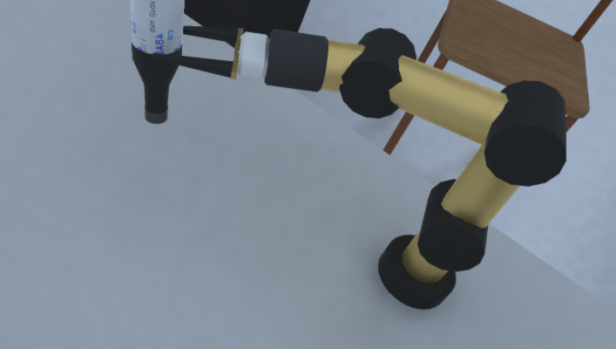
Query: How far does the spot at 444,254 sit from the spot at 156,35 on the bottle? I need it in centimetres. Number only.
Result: 43
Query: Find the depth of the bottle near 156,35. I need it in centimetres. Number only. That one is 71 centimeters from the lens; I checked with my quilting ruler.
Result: 71
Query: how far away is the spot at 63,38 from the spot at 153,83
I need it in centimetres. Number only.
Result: 30
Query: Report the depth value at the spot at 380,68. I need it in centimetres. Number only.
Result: 73
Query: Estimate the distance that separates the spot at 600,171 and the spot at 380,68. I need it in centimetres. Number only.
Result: 194
